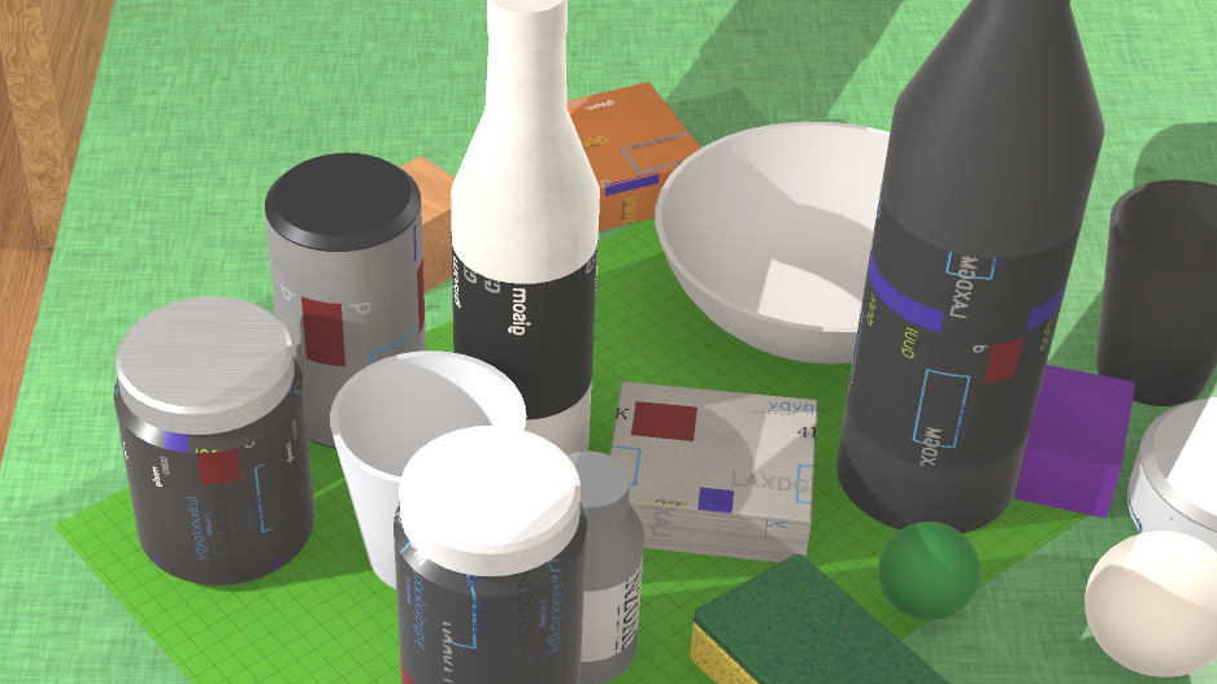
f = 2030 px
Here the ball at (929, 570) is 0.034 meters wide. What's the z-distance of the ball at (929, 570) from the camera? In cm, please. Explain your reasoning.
Physical size = 3.4 cm (your figure)
Opposite edges: (878, 571), (979, 571)
Apparent size = 979 - 878 = 101 px
Depth = focal length × physical size / apparent size = 2030 × 3.4 / 101 = 68.3 cm
